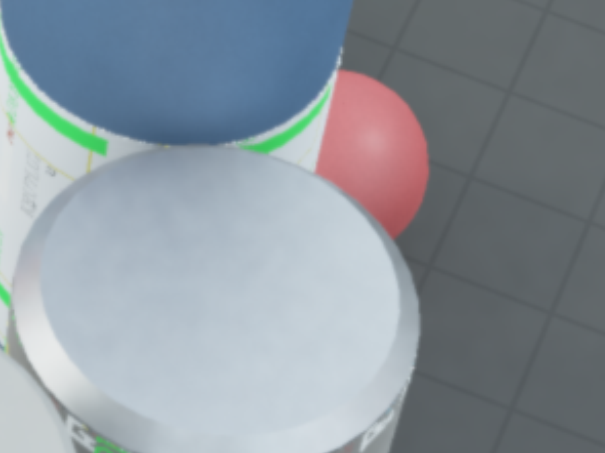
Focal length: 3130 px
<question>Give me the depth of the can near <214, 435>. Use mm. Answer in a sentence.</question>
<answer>The can near <214, 435> sits about 483 mm away.</answer>
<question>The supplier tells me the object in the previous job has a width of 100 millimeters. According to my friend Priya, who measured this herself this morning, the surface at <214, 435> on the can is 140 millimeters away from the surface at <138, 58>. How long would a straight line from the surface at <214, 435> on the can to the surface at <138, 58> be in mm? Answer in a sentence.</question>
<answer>That's given as 140 mm.</answer>
